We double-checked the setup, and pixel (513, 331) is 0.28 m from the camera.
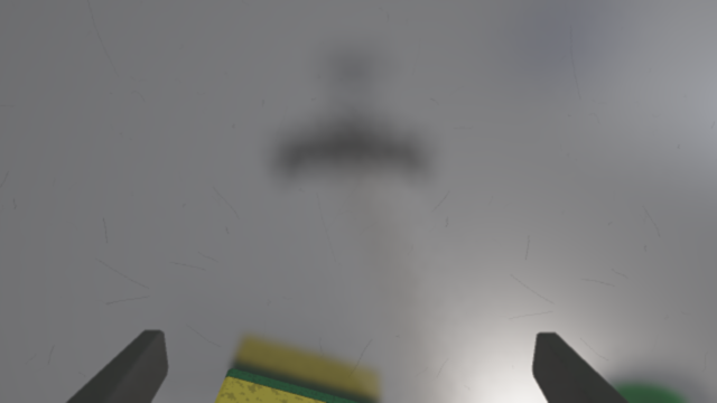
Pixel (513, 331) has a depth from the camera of 0.28 m.
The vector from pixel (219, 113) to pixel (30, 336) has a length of 0.18 m.
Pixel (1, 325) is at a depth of 0.27 m.
